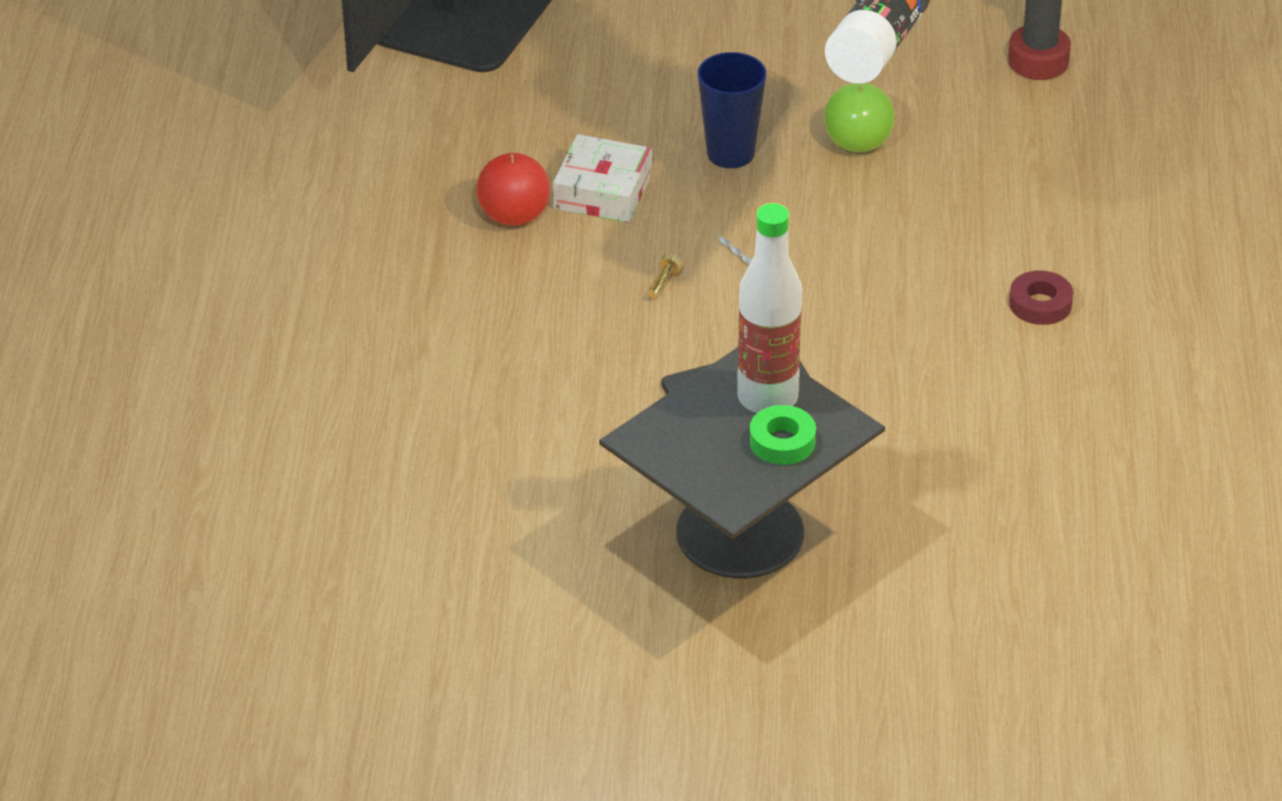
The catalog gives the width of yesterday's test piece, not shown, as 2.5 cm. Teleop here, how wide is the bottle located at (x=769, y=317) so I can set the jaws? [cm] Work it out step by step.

Distance ≈ 334.5 cm
Endpoints: (740, 307), (801, 309)
Size in the image = √((801 − 740)² + (309 − 307)²) = 61 px
Focal length ≈ 3500 px
Real size = distance × size in the image / focal length = 334.5 × 61 / 3500 = 5.8 cm
